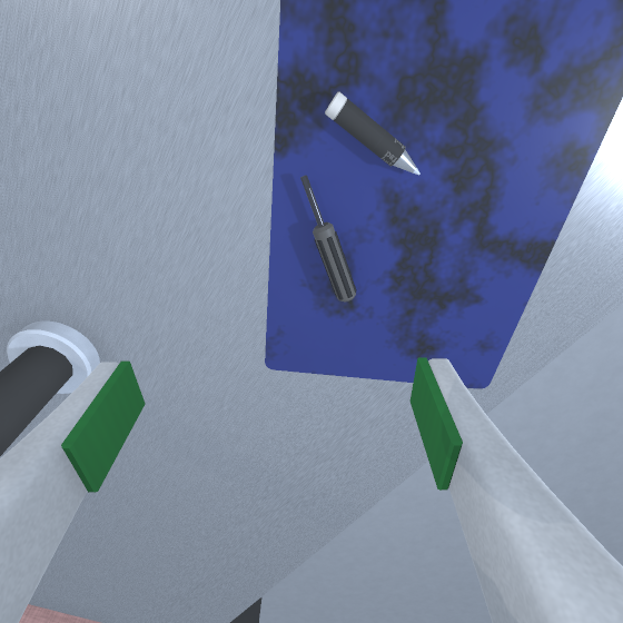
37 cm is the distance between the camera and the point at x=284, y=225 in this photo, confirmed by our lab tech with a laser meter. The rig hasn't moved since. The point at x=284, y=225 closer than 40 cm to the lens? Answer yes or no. Yes.
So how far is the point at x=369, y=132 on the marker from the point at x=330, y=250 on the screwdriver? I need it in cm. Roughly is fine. 11 cm.
